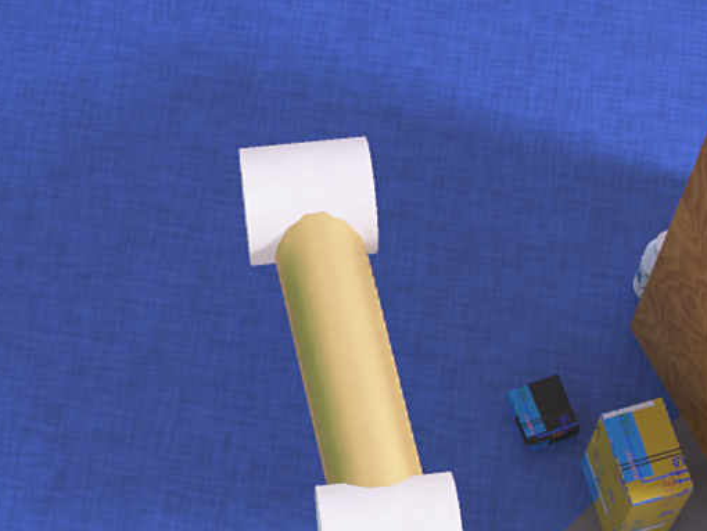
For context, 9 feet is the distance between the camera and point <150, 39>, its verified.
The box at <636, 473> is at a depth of 8 feet.
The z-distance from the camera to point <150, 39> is 9 feet.
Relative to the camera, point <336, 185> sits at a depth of 7 feet.
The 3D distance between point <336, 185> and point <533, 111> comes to 2 feet.
